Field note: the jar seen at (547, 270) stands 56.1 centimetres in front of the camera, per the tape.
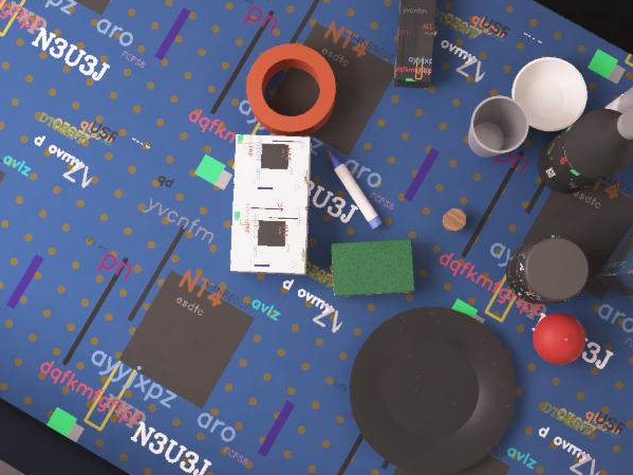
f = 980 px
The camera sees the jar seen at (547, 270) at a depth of 56.1 centimetres.
